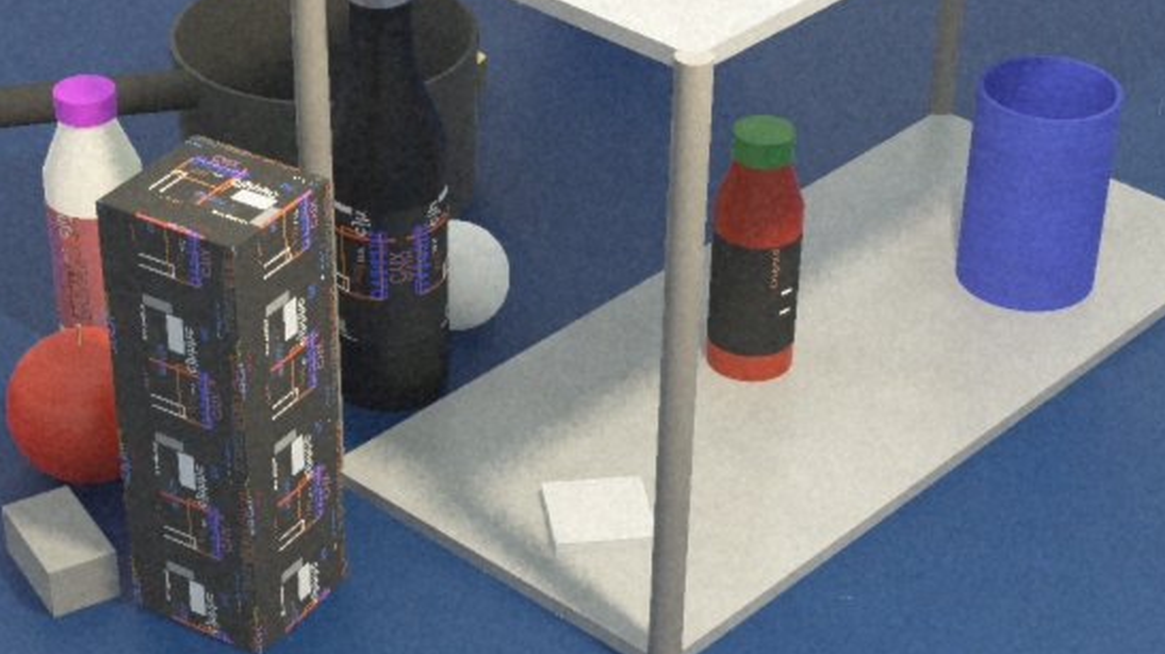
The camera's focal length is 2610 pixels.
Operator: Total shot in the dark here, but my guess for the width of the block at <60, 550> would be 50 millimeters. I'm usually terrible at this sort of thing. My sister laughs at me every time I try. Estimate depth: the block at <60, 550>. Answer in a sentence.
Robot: Seen from the camera, the block at <60, 550> lies at a depth of 1168 millimeters.
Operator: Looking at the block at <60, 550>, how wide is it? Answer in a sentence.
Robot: In reality, the block at <60, 550> is 37 millimeters wide.
